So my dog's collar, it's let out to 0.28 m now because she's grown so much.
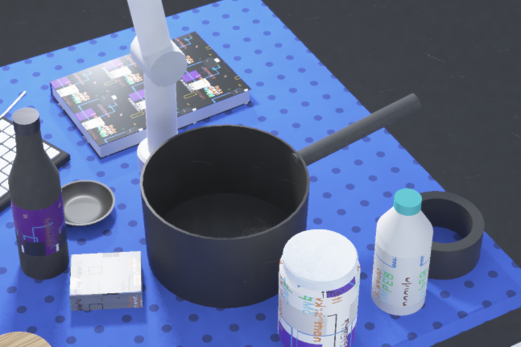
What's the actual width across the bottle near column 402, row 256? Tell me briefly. Just about 0.06 m.
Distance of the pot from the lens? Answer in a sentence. The pot sits about 1.61 m away.
